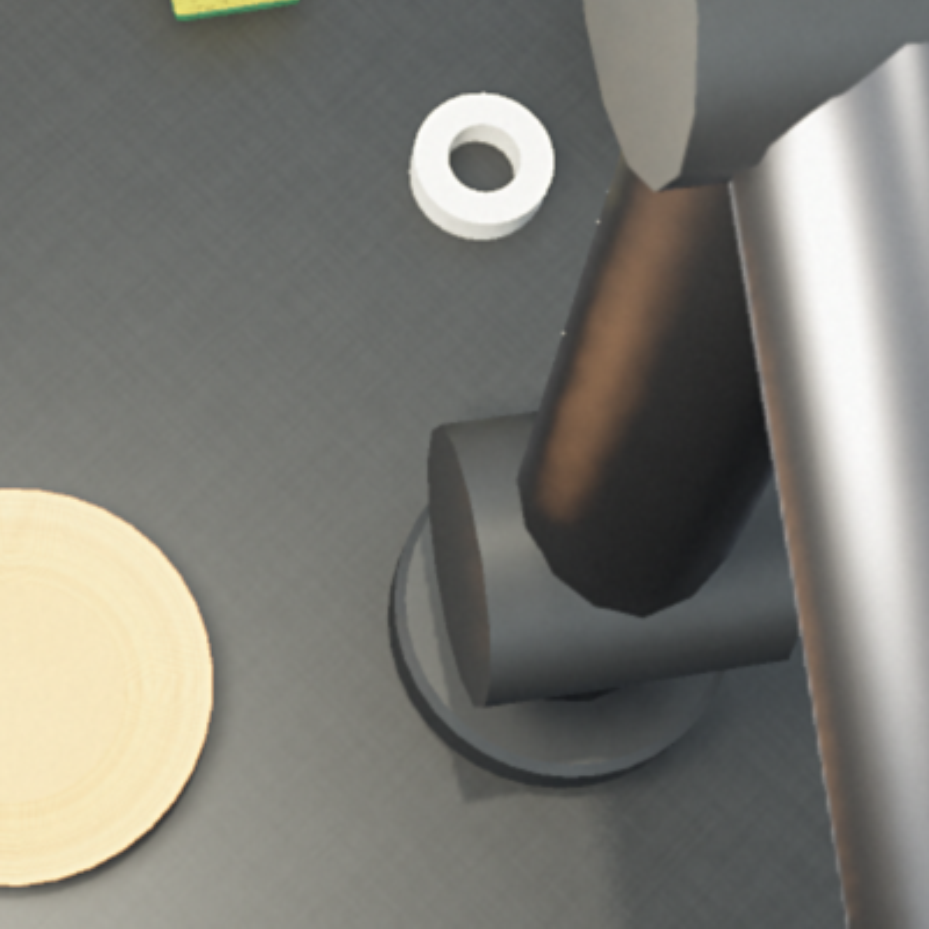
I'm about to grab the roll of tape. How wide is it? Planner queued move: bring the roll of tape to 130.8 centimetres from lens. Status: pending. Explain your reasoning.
Distance ≈ 116.1 cm
Edge pixels: (416, 145), (543, 187)
Size in pixels = √((543 − 416)² + (187 − 145)²) = 134 px
Focal length ≈ 2750 px
Physical size = distance × size in pixels ÷ focal length = 116.1 × 134 ÷ 2750 = 5.7 cm
